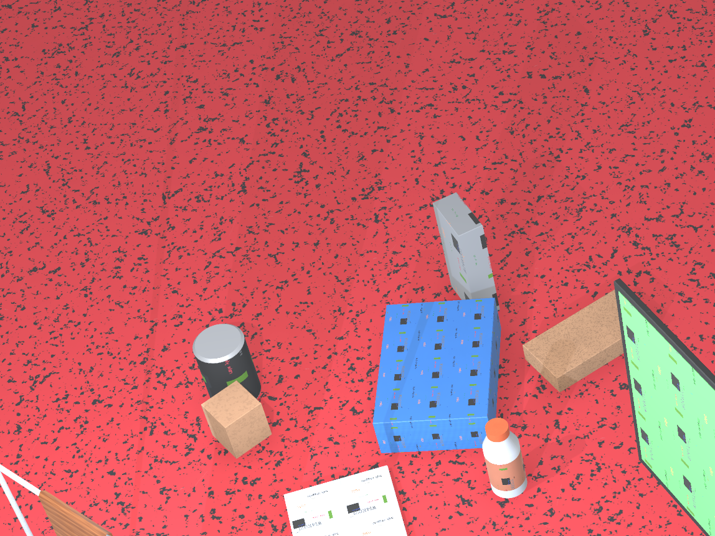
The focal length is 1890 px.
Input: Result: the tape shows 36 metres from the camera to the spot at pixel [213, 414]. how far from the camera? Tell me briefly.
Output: It looks closer to 2.58 metres, so I'd double-check that 36 metres.
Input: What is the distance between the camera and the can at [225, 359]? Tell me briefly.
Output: Close to 2.6 metres.
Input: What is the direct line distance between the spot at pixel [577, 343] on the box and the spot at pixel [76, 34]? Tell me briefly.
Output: Straight line: 1.26 metres.
